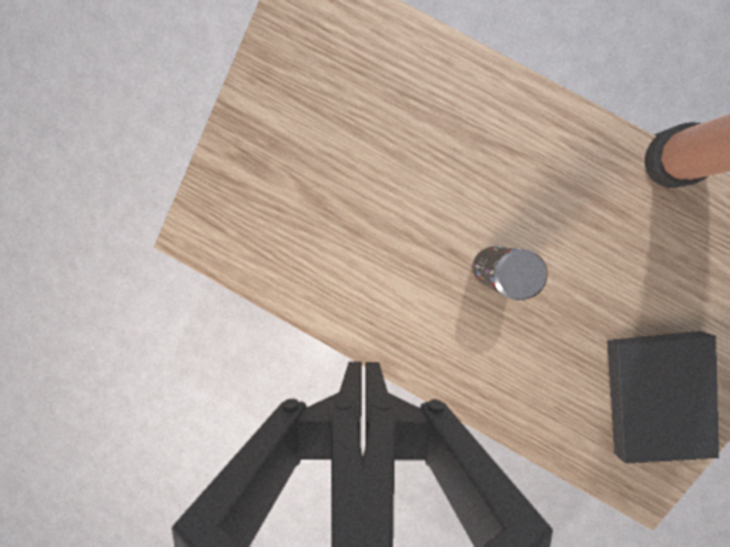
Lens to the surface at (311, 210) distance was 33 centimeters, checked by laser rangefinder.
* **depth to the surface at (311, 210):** 33 centimeters
